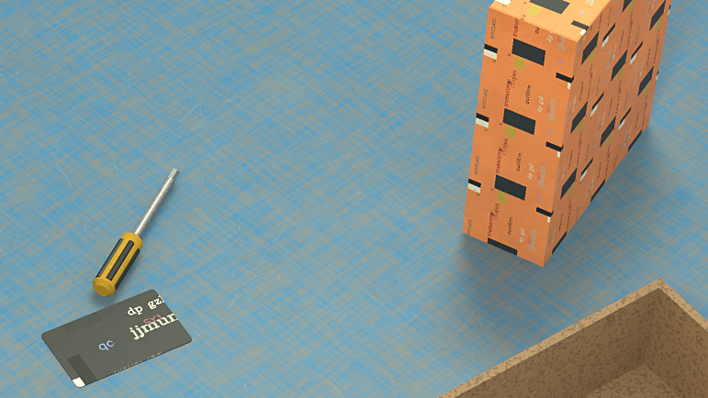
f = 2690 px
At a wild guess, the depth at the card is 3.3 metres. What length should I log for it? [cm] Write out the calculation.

Distance ≈ 176.6 cm
Endpoints: (59, 361), (173, 314)
Size in pixels = √((173 − 59)² + (361 − 314)²) = 123 px
Physical size = distance × size in pixels ÷ focal length = 176.6 × 123 ÷ 2690 = 8.1 cm
